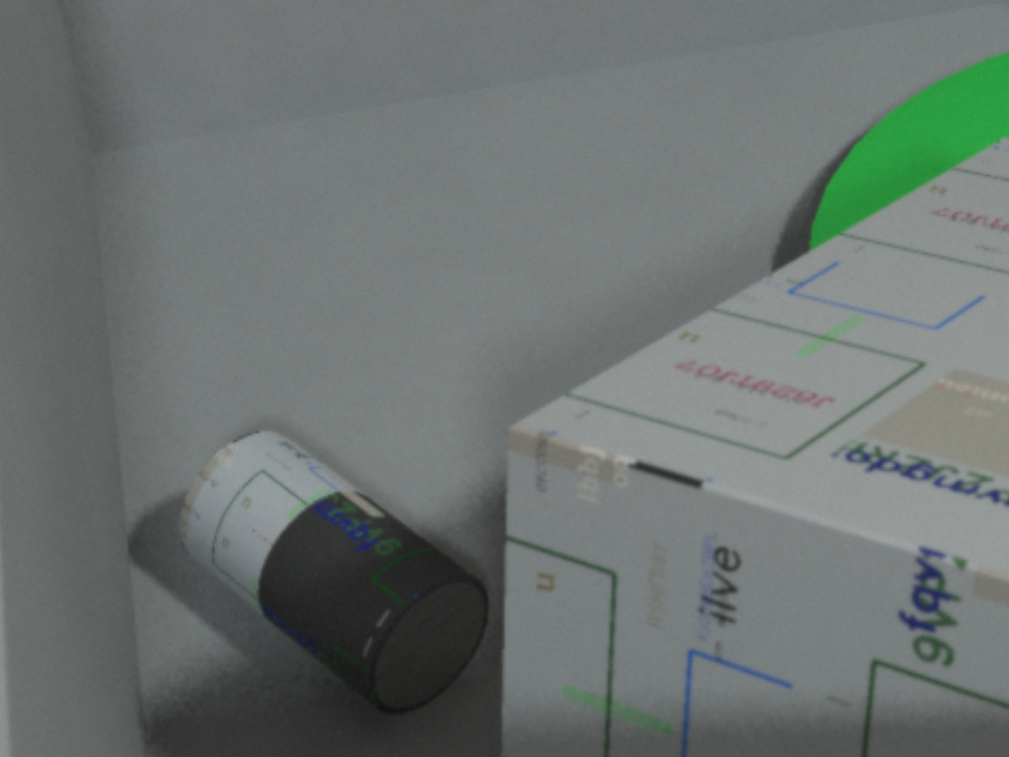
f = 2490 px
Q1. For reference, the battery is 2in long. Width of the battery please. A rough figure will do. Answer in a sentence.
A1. Edge to edge, the battery spans 1in.

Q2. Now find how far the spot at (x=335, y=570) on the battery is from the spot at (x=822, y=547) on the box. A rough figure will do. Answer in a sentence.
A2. The distance from the spot at (x=822, y=547) on the box to the spot at (x=335, y=570) on the battery is 5in.

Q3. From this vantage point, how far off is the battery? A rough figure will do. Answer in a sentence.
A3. The range from the camera to the battery is 15in.

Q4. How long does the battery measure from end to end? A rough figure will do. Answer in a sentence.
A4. The overall length of the battery works out to 2in.

